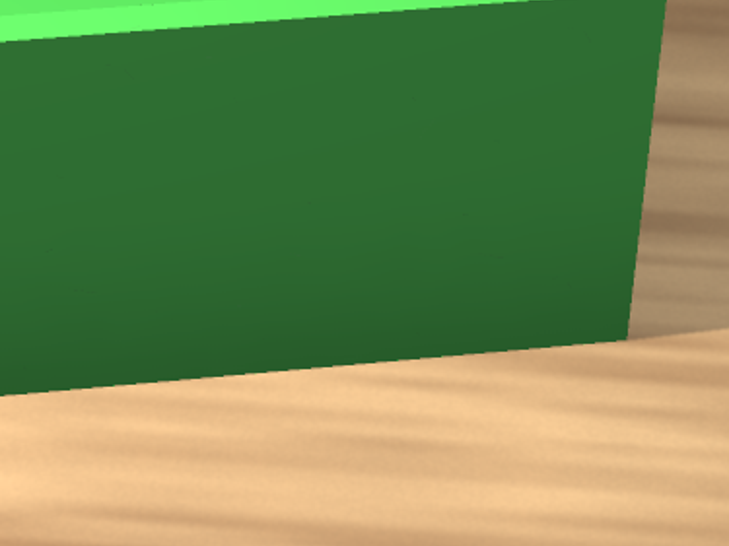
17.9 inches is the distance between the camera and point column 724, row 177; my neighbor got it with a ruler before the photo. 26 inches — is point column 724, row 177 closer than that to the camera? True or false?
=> True.
